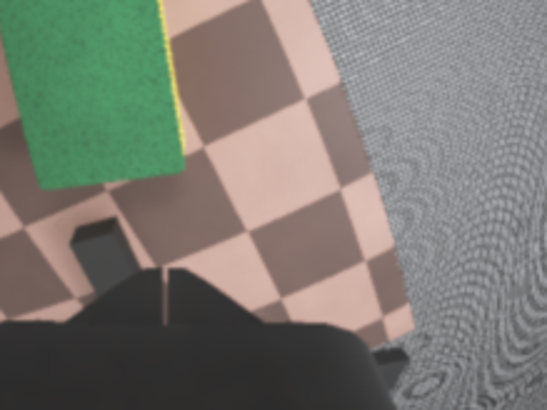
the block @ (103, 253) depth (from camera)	22.5 cm
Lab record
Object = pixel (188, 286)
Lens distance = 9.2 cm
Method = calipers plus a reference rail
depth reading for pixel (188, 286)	9.2 cm
